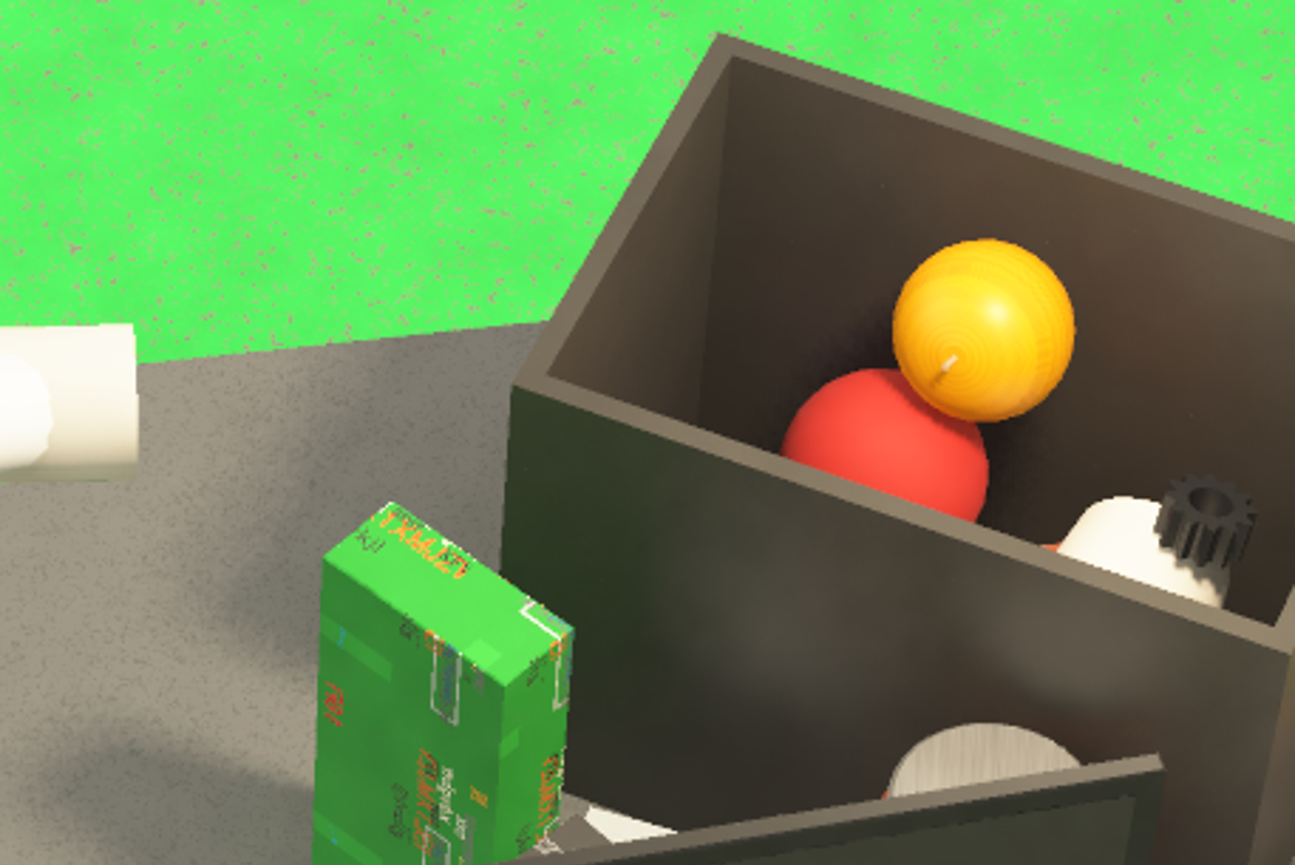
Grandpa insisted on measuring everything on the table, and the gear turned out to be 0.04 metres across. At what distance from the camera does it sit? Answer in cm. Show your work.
True size ≈ 4.0 cm (your figure)
Opposite edges: (1160, 505), (1249, 535)
Apparent size = √((1249 − 1160)² + (535 − 505)²) = 94 px
Focal length ≈ 6920 px
Distance = focal length × true size / apparent size = 6920 × 4.0 / 94 = 294.5 cm
